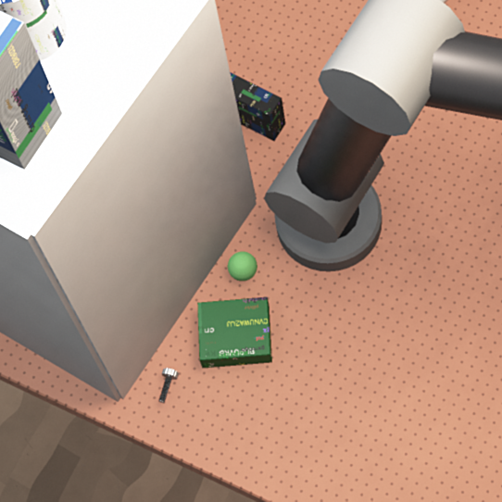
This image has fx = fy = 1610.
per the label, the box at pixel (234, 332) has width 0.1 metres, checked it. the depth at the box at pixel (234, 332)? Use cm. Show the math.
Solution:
Actual size ~ 10.0 cm (your figure)
Edges: (198, 335), (269, 329)
Apparent size = sqrt((269 - 198)**2 + (335 - 329)**2) = 71 px
Depth = focal length * actual size / apparent size = 1610 * 10.0 / 71 = 226.8 cm
